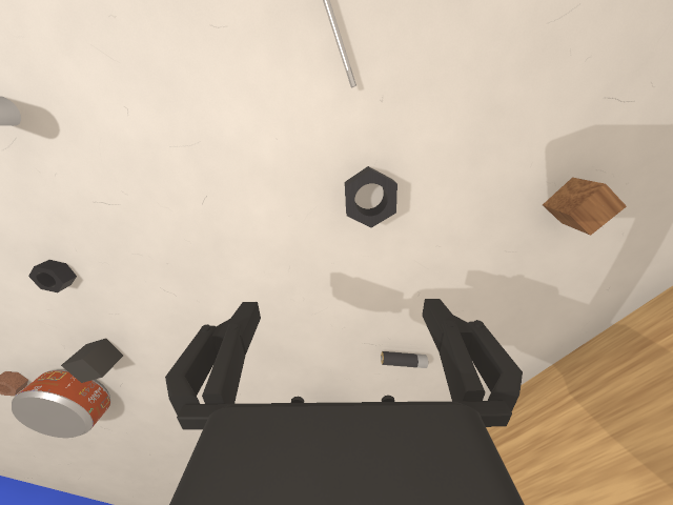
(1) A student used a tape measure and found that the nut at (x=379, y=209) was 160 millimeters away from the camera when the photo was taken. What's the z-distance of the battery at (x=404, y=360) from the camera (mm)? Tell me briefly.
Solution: It's 219 millimeters away.
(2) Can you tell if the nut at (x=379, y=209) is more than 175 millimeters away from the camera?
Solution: No.
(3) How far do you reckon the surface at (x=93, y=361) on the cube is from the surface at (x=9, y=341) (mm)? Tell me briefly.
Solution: Straight line: 95 millimeters.
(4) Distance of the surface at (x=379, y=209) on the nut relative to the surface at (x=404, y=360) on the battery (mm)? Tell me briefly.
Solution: 140 millimeters
